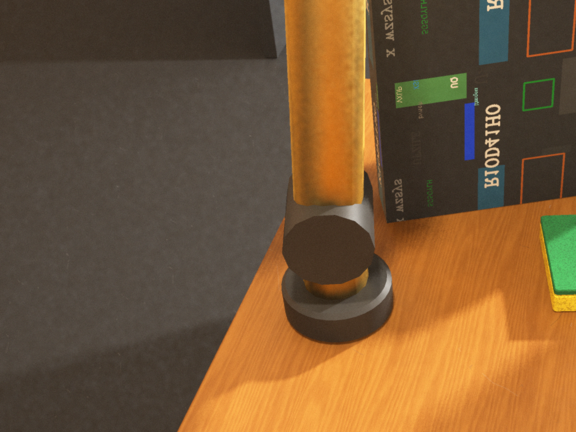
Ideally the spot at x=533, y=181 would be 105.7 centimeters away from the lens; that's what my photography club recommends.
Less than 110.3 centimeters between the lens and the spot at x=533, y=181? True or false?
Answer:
true
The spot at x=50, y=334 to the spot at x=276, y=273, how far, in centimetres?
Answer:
103.9 centimeters
